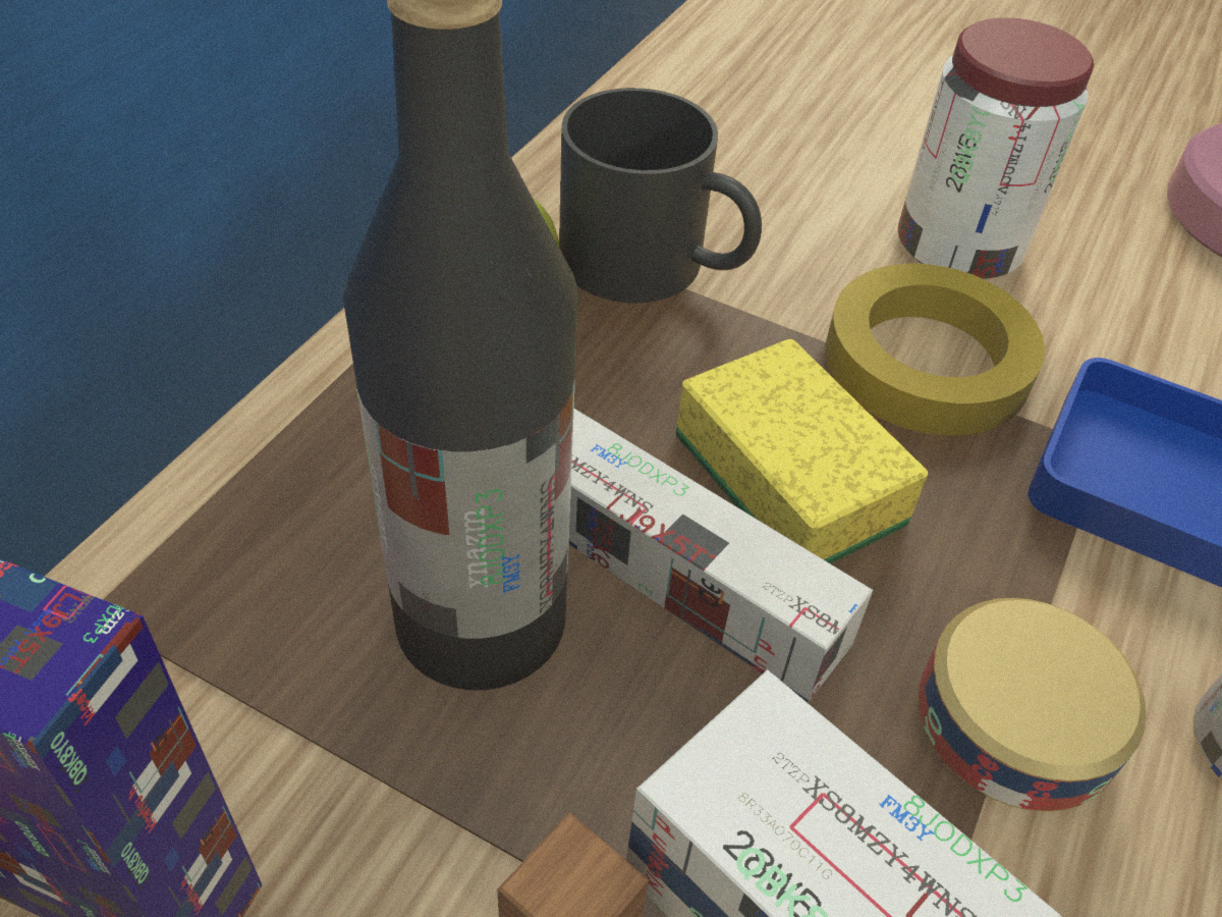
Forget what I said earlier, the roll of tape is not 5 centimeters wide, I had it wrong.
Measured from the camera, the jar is 62 centimeters away.
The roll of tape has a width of 11 centimeters.
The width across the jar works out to 8 centimeters.
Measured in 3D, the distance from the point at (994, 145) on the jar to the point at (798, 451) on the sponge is 23 centimeters.
